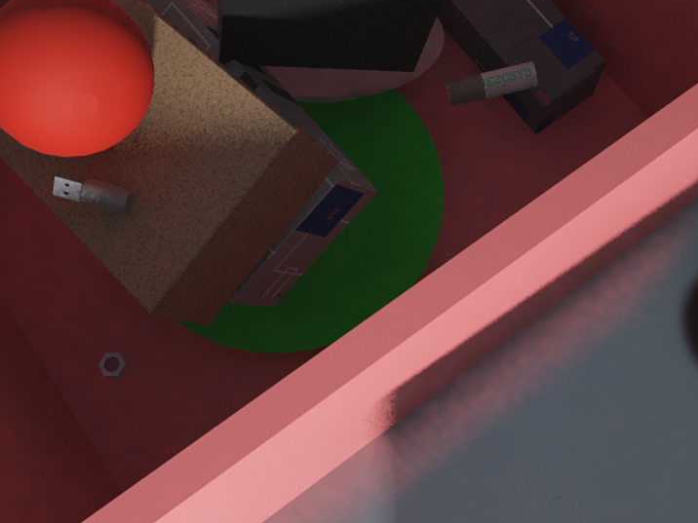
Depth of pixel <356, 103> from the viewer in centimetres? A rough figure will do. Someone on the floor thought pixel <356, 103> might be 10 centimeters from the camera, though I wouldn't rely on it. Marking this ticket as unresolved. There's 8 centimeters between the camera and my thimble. 54 centimeters
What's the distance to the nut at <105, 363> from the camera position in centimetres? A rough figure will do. 51 centimeters
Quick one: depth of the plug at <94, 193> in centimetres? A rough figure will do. 37 centimeters
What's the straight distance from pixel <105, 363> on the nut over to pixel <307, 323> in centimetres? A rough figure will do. 11 centimeters
